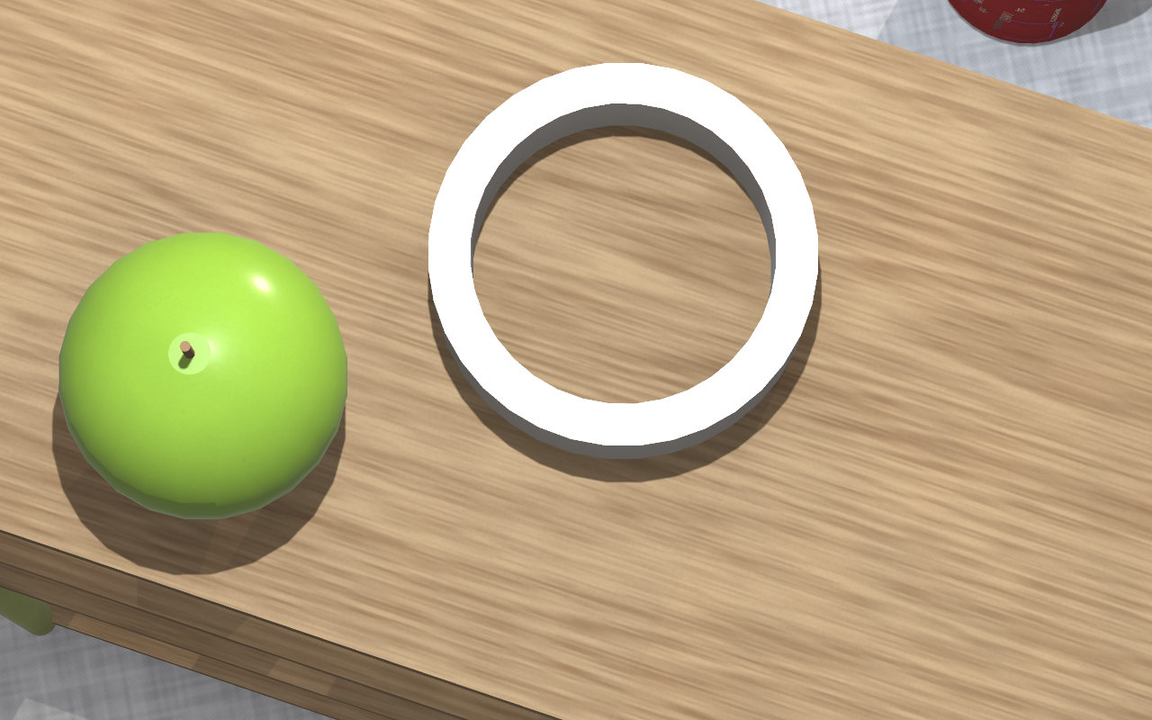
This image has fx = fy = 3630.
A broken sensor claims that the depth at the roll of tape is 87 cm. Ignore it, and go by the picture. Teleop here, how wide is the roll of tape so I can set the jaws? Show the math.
Distance from the camera ≈ 90.0 cm
Edges: (428, 260), (817, 260)
Apparent size = 817 - 428 = 389 px
Real size = distance from the camera · apparent size / focal length = 90.0 · 389 / 3630 = 9.6 cm
